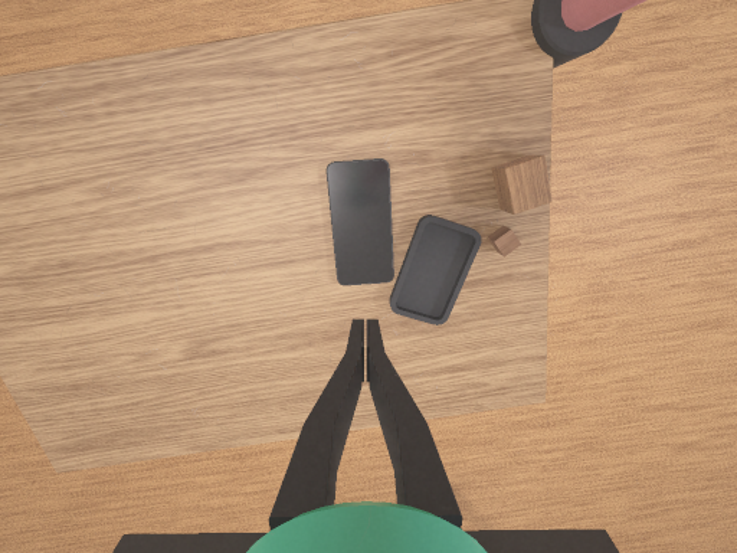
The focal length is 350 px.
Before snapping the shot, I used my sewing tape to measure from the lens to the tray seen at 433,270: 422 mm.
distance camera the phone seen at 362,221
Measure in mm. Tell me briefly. That's 395 mm.
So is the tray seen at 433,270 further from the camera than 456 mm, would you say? no
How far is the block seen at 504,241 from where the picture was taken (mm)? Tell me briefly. The camera is 393 mm from the block seen at 504,241.
